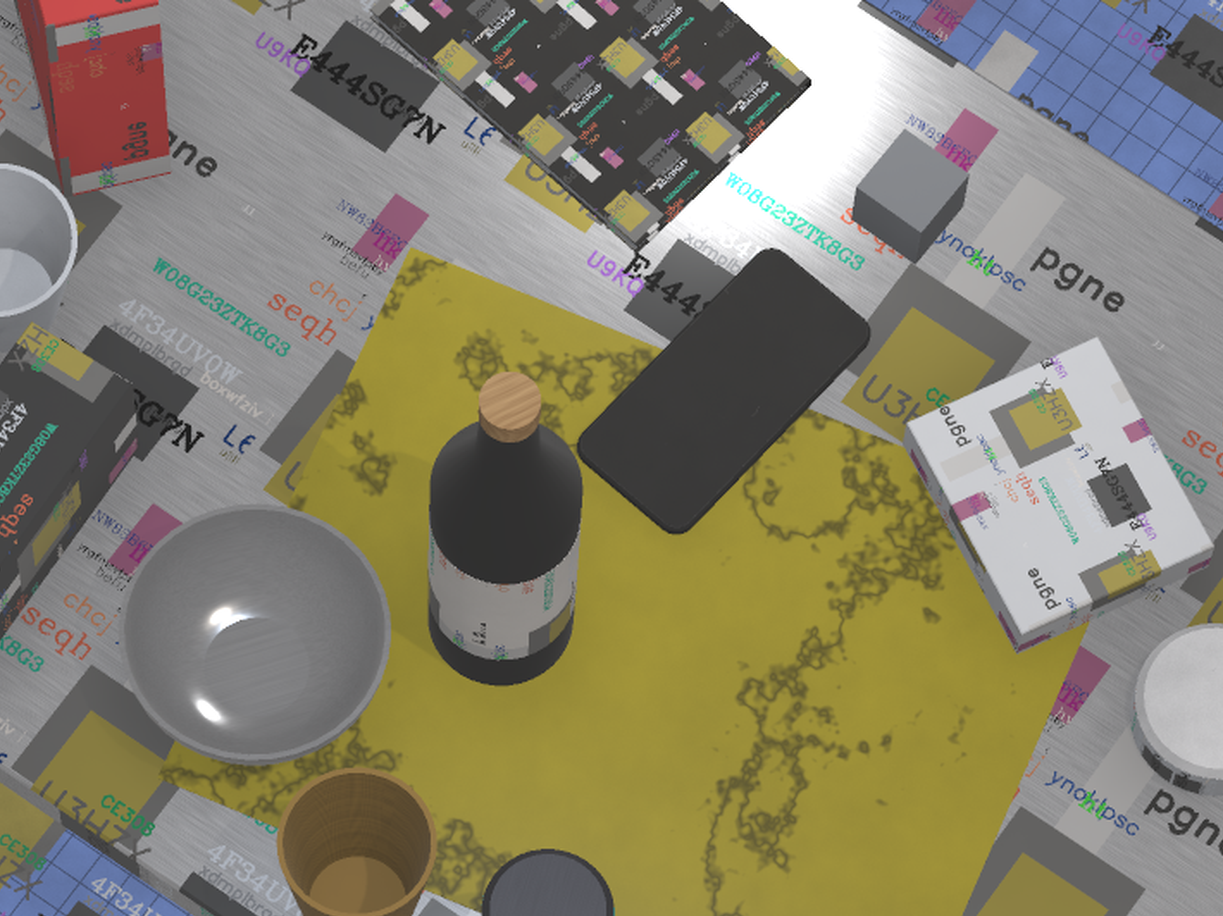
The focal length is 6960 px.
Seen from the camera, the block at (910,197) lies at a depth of 3.7 meters.
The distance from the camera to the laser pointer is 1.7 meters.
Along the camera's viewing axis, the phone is 3.7 meters out.
